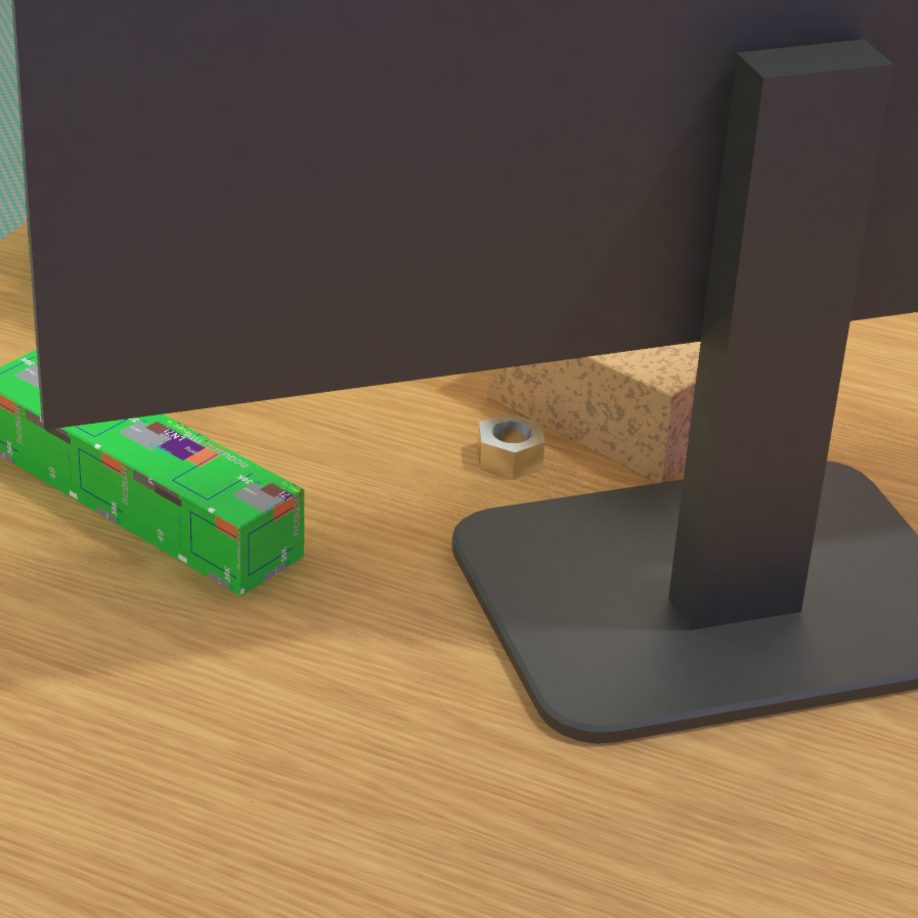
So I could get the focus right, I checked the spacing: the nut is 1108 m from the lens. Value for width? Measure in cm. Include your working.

1108 m can't be right, so I'll go by the picture.
Depth ≈ 110.8 cm
Edges: (478, 446), (543, 446)
Span in the image = 543 - 478 = 65 px
Focal length ≈ 2190 px
Physical span = depth * span in the image / focal length = 110.8 * 65 / 2190 = 3.3 cm
